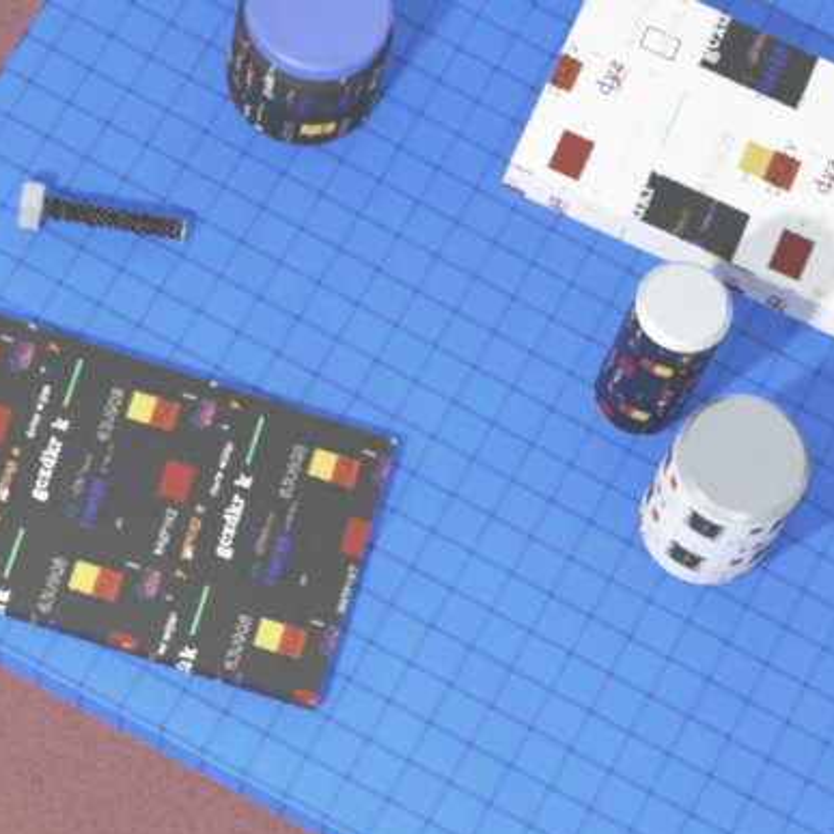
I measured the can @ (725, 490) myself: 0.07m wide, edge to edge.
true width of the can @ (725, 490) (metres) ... 0.07
